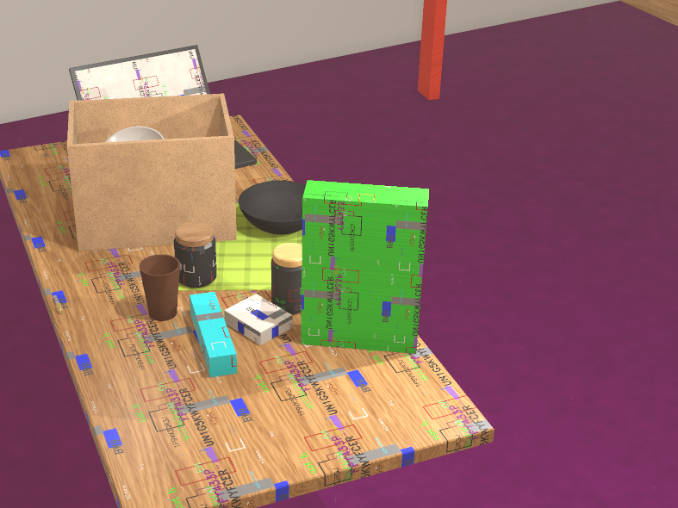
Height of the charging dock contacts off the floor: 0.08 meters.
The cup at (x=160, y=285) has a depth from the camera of 1.9 meters.
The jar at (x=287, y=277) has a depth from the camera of 1.9 meters.
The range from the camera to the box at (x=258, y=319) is 1.9 meters.
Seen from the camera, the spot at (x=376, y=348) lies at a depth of 1.9 meters.
